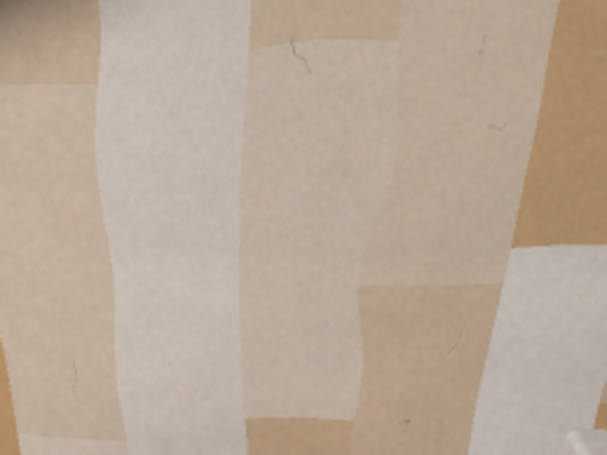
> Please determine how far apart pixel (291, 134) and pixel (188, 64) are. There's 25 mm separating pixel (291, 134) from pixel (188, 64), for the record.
25 mm
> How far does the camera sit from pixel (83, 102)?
178 mm
